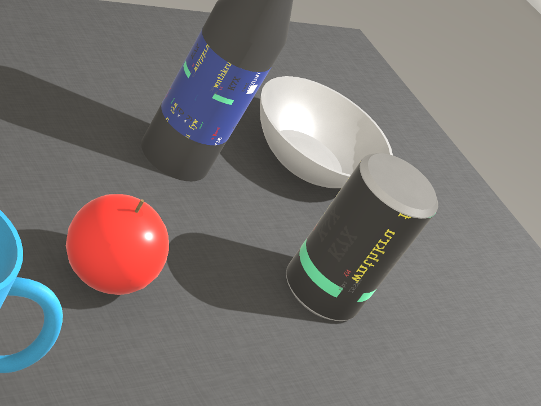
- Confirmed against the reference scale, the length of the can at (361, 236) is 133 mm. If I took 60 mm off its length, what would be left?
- 73 mm
